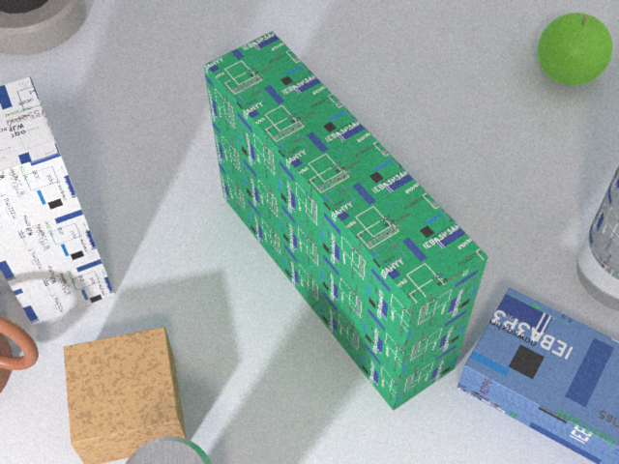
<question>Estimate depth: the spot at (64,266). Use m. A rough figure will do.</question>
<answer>The distance from the camera to the spot at (64,266) is 0.65 m.</answer>
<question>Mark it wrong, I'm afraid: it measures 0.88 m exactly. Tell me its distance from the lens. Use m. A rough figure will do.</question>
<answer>The spot at (64,266) is at a depth of 0.88 m.</answer>
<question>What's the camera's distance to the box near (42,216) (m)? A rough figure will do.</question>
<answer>The camera is separated from the box near (42,216) by 0.81 m.</answer>
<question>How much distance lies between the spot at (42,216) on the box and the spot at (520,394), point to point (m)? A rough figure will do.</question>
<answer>The straight-line distance between the spot at (42,216) on the box and the spot at (520,394) is 0.47 m.</answer>
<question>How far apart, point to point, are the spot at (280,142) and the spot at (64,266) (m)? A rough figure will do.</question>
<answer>The spot at (280,142) and the spot at (64,266) are 0.26 m apart.</answer>
